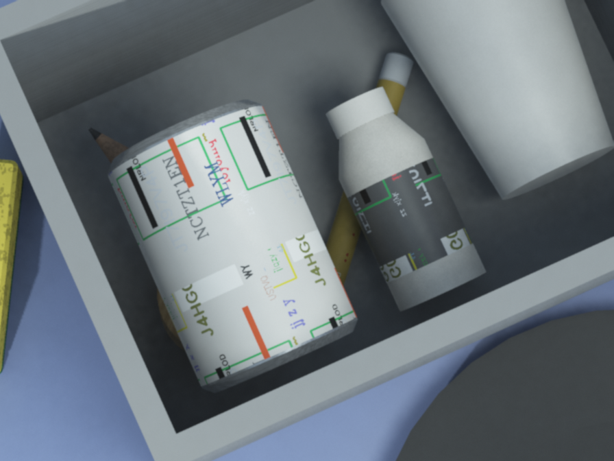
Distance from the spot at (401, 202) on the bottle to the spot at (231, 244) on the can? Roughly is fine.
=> 0.12 metres
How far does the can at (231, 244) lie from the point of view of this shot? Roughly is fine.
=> 0.78 metres
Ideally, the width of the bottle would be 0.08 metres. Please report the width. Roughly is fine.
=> 0.04 metres
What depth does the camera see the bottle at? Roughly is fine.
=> 0.87 metres
